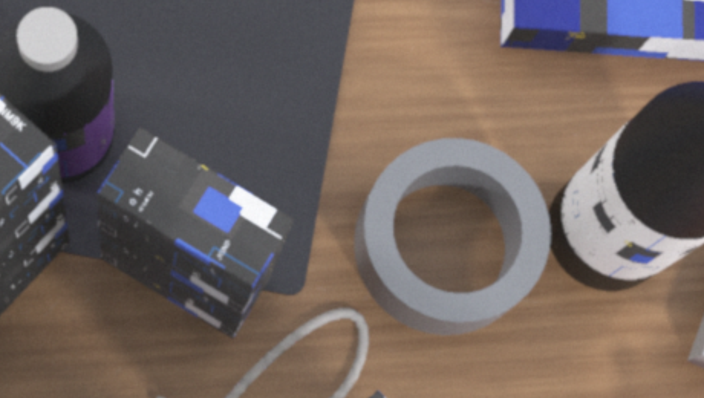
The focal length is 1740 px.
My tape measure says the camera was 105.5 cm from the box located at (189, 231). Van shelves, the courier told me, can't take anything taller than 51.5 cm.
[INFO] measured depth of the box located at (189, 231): 105.5 cm.
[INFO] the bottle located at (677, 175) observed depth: 105.5 cm.
